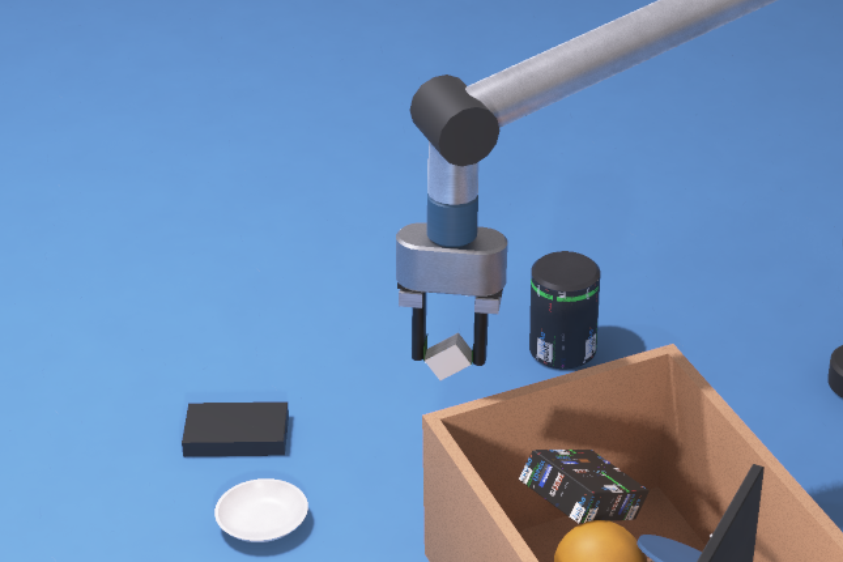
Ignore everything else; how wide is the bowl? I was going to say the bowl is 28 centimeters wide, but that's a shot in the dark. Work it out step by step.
Depth: about 179.7 cm
Opposite edges: (214, 510), (306, 510)
Size in the image = 306 - 214 = 92 px
Focal length: about 1860 px
Physical size = depth * size in the image / focal length = 179.7 * 92 / 1860 = 8.9 cm
